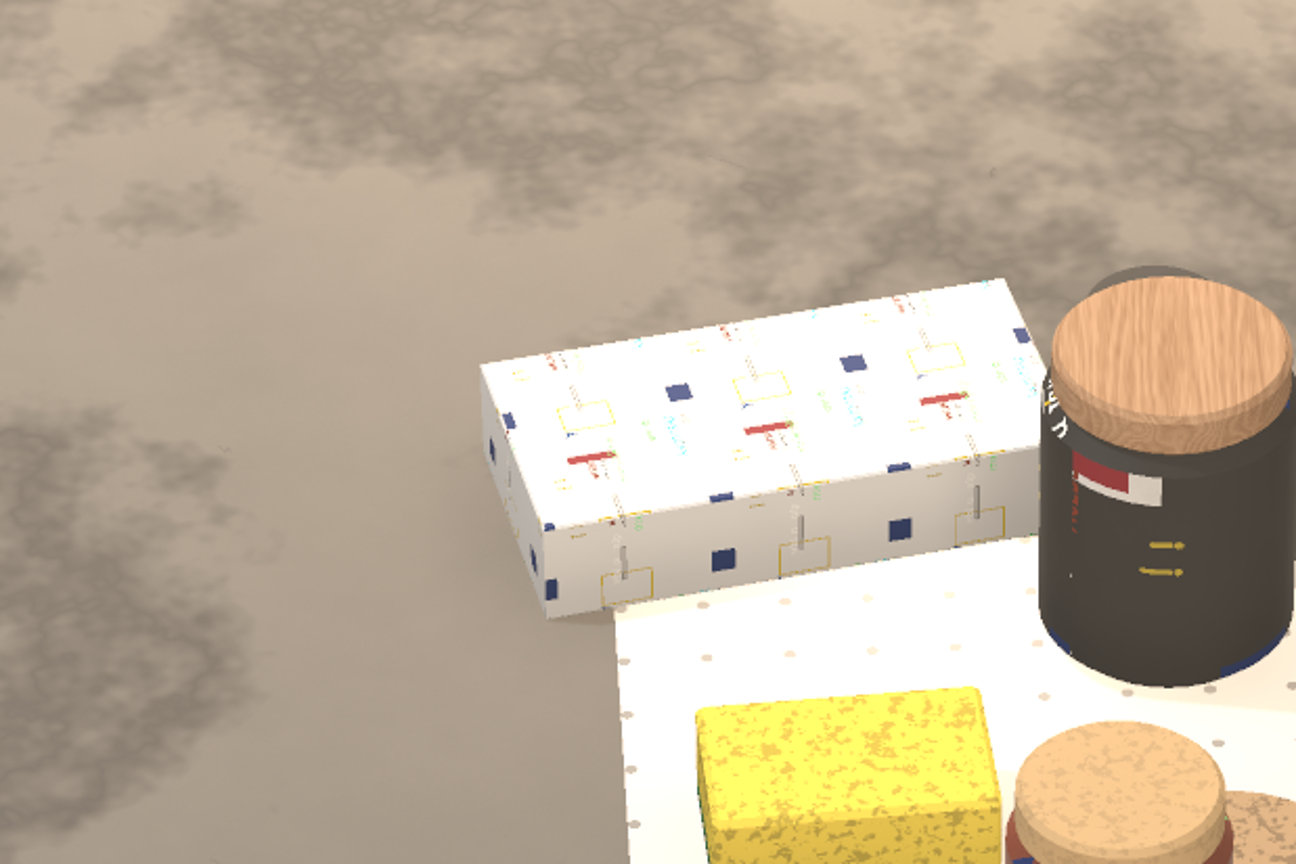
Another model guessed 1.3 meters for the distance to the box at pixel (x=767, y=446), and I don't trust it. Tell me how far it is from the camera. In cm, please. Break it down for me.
Physical size ≈ 17.1 cm
Edges: (502, 493), (1039, 404)
Size in pixels = √((1039 − 502)² + (493 − 404)²) = 544 px
Focal length ≈ 8280 px
Depth = focal length × physical size ÷ size in pixels = 8280 × 17.1 ÷ 544 = 260.3 cm
